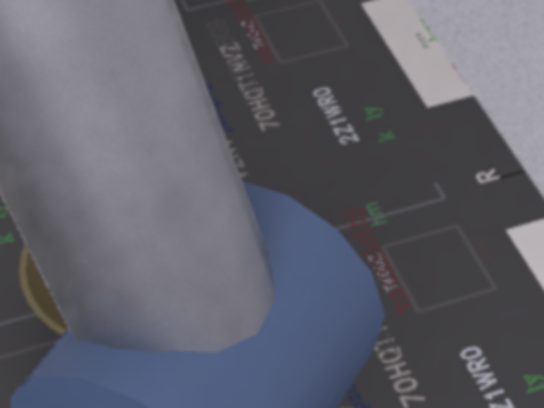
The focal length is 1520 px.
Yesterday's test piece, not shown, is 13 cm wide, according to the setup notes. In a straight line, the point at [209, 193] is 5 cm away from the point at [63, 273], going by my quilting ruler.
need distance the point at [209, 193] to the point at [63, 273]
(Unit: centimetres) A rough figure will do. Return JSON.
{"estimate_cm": 5}
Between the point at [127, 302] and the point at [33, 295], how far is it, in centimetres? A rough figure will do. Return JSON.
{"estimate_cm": 34}
